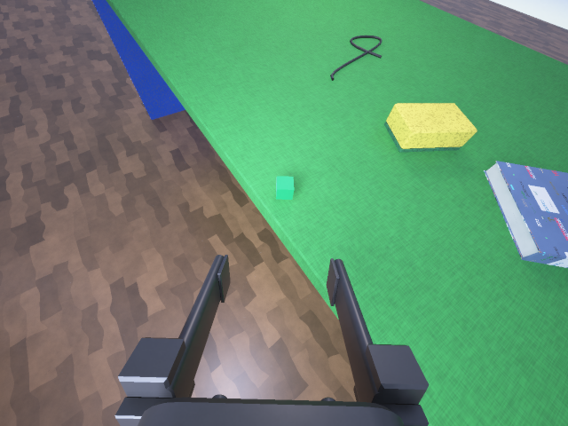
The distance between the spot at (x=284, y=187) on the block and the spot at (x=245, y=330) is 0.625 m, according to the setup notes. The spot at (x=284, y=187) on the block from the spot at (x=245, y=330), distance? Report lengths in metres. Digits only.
0.625
